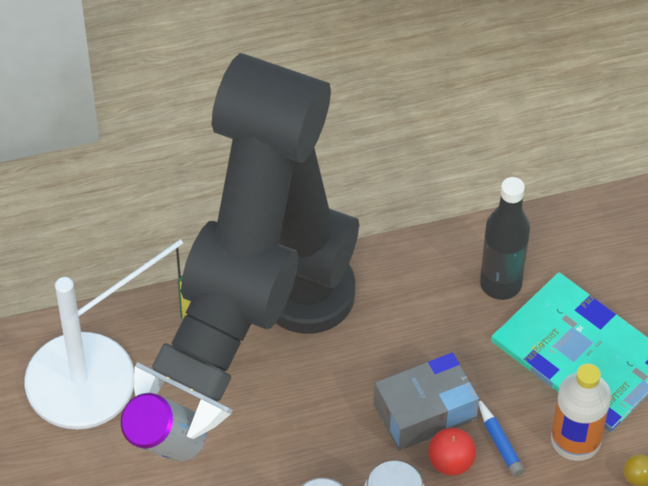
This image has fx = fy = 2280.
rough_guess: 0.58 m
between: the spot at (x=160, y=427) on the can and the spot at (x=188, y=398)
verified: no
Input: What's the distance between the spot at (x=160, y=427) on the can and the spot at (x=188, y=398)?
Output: 0.45 m.
